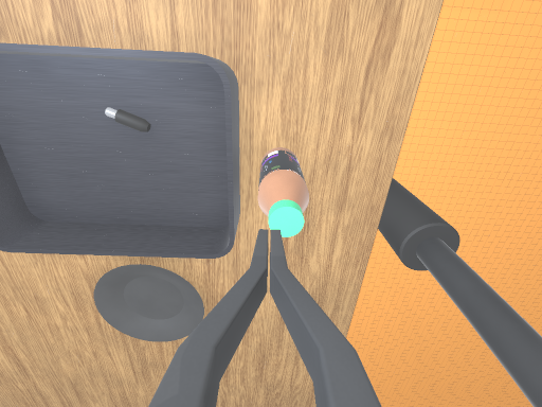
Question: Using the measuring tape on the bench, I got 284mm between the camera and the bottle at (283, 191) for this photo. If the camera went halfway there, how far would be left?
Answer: 142mm

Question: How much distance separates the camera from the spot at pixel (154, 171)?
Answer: 431mm

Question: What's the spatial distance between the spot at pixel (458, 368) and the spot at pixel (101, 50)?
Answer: 3422mm

